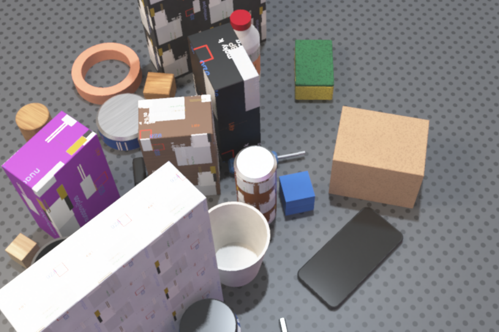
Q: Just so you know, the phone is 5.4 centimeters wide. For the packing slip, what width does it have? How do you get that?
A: Physical size: about 5.4 cm, as given
No estimate is needed, so the answer is 5.4 cm.
